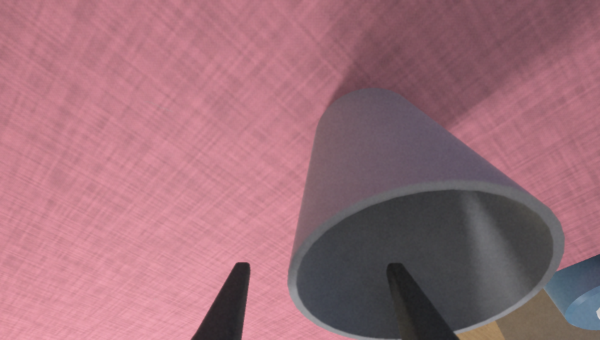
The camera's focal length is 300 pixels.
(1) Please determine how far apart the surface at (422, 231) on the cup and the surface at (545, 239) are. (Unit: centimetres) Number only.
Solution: 6.3
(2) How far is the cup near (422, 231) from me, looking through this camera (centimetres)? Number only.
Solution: 15.2
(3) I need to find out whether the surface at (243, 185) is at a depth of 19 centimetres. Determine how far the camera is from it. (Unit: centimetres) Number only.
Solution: 20.1
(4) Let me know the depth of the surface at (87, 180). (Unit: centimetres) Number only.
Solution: 19.9
